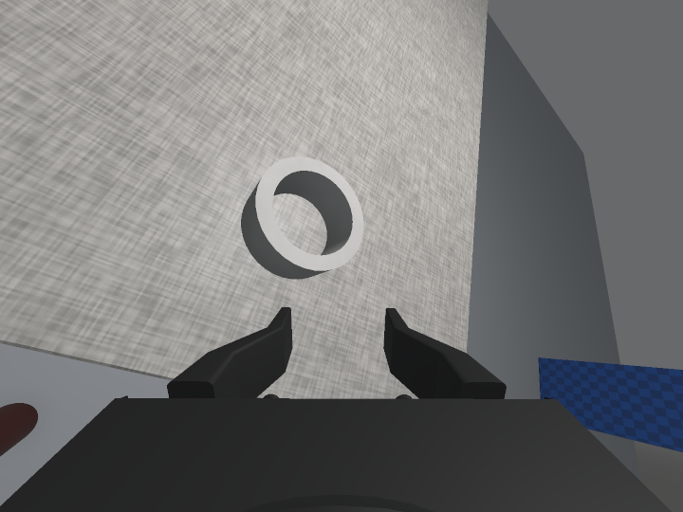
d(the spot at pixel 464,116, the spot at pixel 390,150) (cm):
27.6
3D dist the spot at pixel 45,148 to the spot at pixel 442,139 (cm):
49.4
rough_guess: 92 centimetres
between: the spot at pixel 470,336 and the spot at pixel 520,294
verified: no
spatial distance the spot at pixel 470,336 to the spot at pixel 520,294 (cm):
83.9
